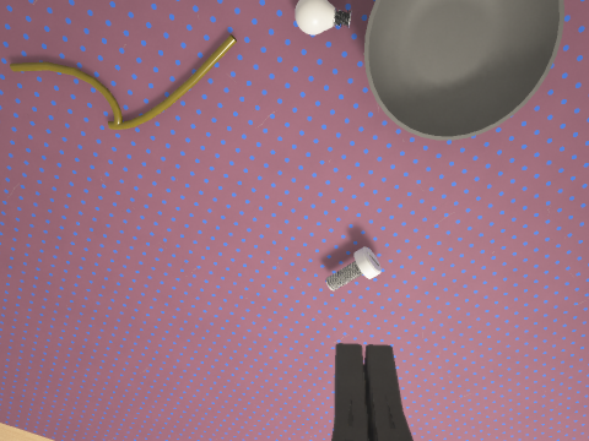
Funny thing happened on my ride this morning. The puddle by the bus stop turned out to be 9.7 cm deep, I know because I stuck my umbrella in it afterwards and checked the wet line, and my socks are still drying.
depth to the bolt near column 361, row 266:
33 cm
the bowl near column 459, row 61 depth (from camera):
26 cm
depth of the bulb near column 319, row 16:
24 cm
